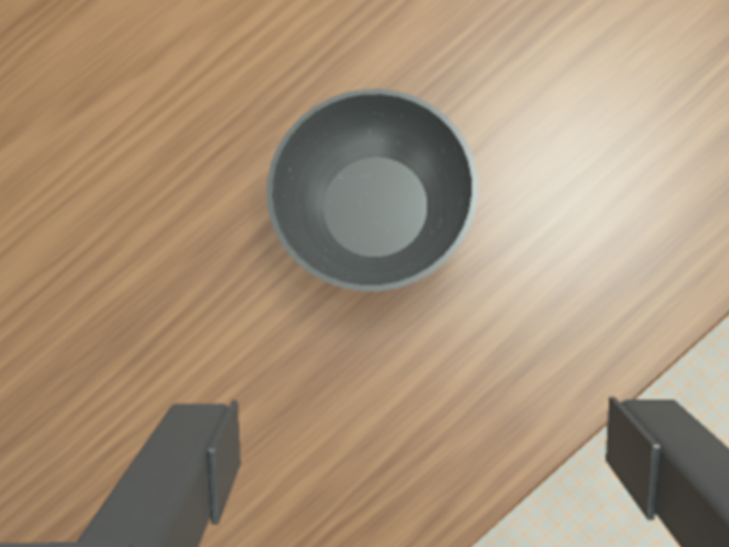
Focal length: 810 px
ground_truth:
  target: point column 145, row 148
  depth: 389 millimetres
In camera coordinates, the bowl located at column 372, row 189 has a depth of 373 millimetres.
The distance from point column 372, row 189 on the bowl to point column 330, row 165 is 22 millimetres.
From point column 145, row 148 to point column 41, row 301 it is 86 millimetres.
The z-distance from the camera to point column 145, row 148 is 389 millimetres.
